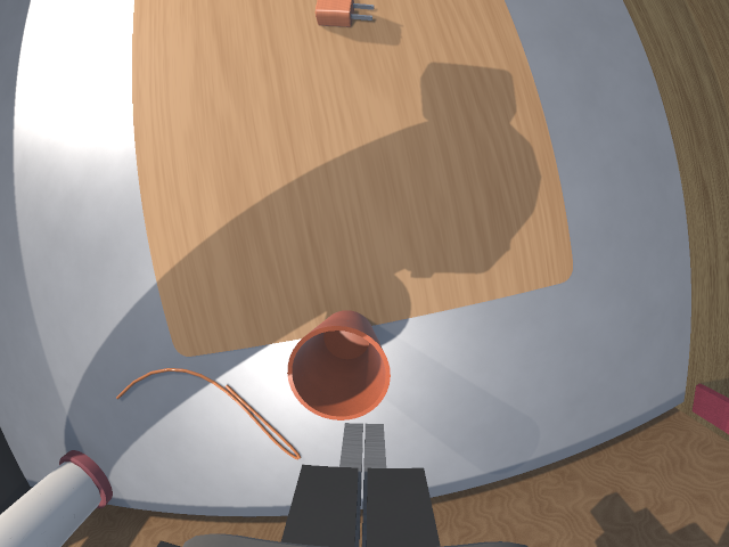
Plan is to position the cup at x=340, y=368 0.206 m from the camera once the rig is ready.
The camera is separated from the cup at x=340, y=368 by 0.285 m.
